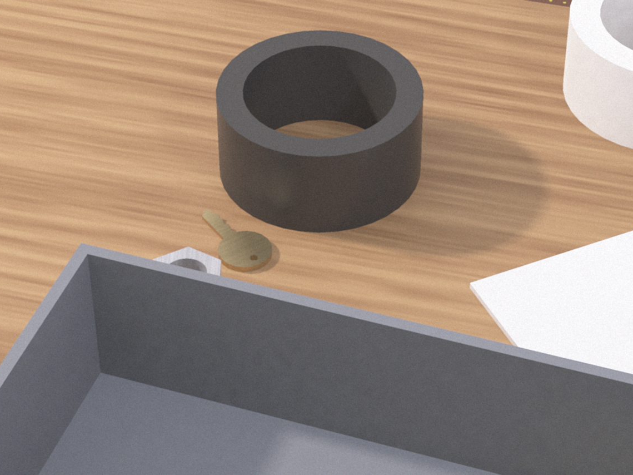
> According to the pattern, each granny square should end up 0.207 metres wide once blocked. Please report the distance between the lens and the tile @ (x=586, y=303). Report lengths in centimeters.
93.3
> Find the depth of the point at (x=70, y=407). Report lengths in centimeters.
87.5
